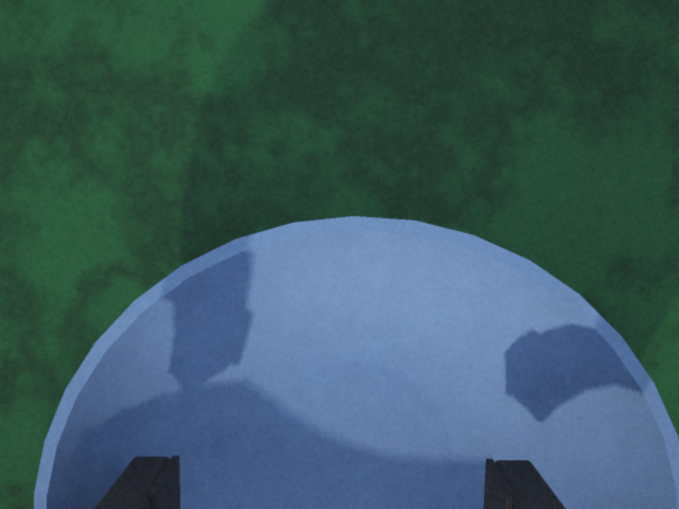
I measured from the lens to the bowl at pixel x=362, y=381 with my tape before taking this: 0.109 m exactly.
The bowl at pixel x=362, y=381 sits 0.109 m from the camera.
